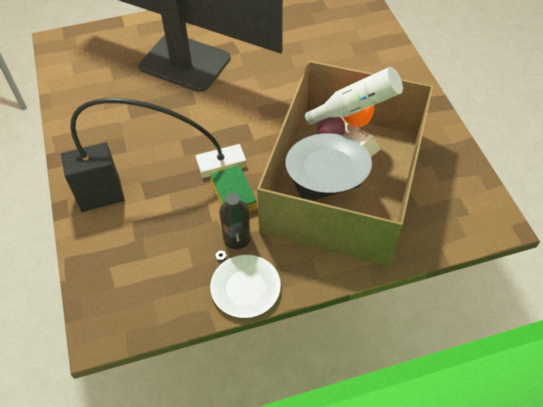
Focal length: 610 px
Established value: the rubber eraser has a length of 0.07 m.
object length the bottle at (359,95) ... 0.24 m
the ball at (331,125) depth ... 1.39 m
